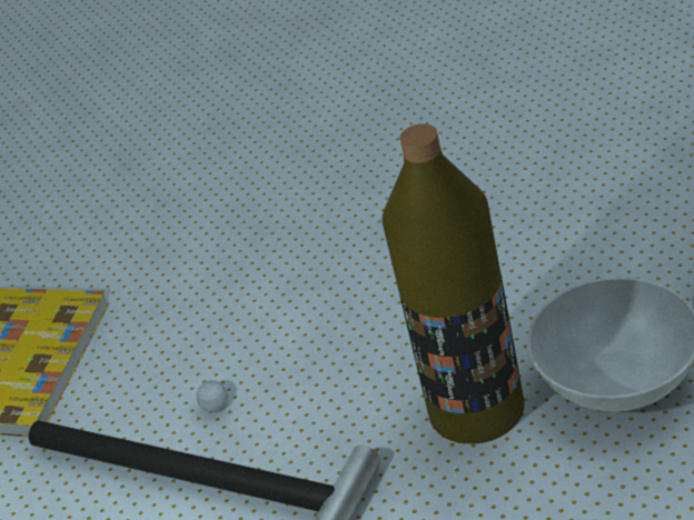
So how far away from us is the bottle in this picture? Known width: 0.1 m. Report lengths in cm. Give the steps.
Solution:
Physical span ≈ 10.0 cm (as stated)
Edges: (399, 295), (500, 271)
Apparent span = √((500 − 399)² + (295 − 271)²) = 104 px
Focal length ≈ 1540 px
Depth = focal length × physical span ÷ apparent span = 1540 × 10.0 ÷ 104 = 148.1 cm
